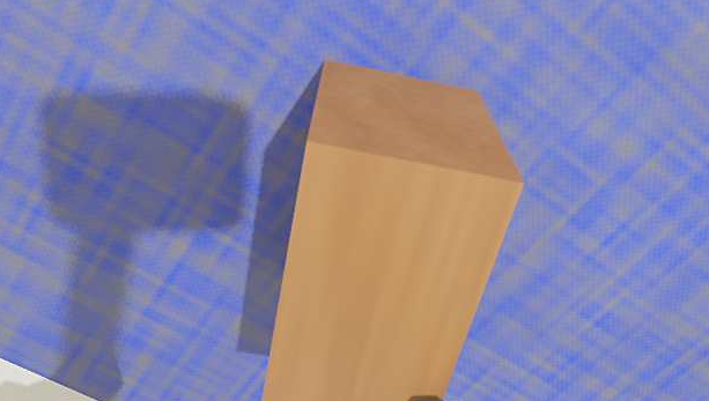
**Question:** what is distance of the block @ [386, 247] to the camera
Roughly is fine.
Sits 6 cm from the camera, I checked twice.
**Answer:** 6 cm

